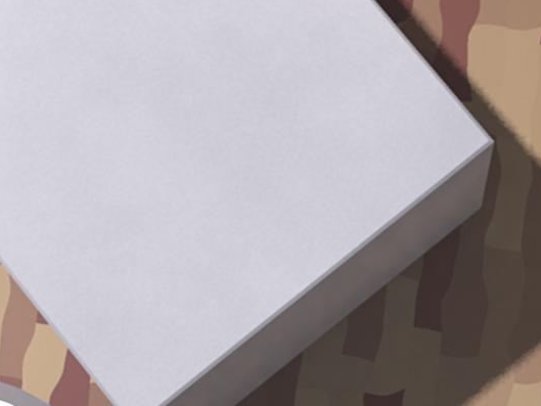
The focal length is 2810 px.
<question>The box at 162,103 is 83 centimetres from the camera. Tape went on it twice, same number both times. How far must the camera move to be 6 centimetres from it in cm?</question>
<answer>77 centimetres</answer>
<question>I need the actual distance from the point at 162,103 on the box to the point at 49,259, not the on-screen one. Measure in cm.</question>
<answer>5.7 centimetres</answer>
